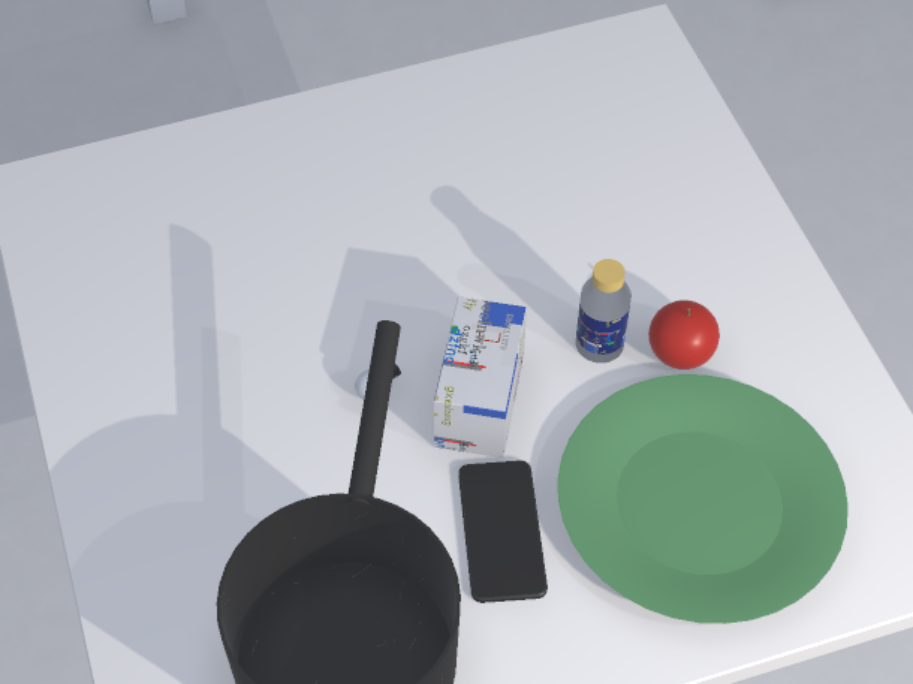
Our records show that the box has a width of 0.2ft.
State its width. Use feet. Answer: 0.2ft
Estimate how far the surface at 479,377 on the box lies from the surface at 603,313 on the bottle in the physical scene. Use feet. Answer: ~0.4ft
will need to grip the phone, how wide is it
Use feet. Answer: ~0.2ft
